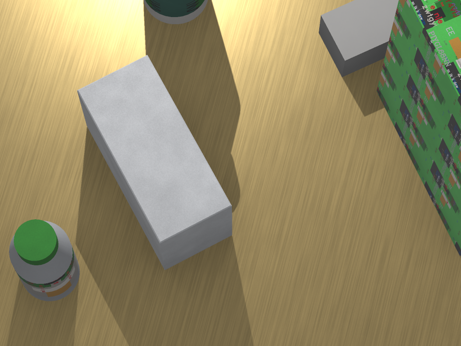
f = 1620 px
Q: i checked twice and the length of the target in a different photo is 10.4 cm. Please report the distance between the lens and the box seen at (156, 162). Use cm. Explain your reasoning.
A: True size ≈ 14.9 cm
Edges: (109, 74), (204, 249)
Size in pixels = √((204 - 109)² + (249 - 74)²) = 199 px
Depth = focal length × true size / size in pixels = 1620 × 14.9 / 199 = 121.3 cm
